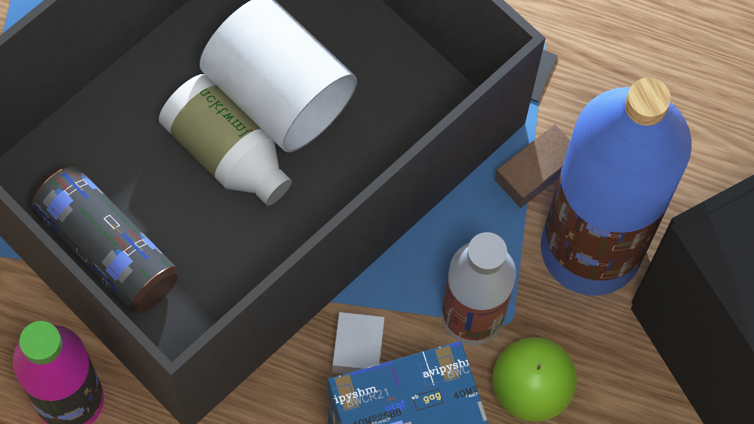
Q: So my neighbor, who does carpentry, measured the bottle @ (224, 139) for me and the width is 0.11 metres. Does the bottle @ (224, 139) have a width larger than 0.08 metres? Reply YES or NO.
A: YES
